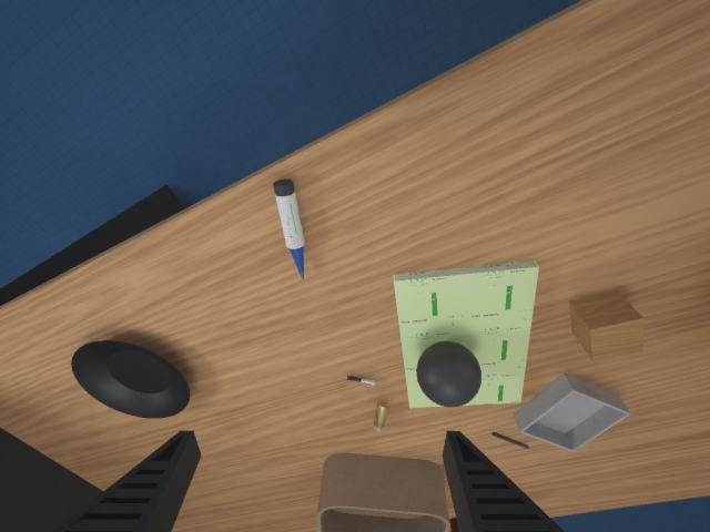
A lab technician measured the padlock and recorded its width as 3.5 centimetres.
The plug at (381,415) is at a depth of 44.1 centimetres.
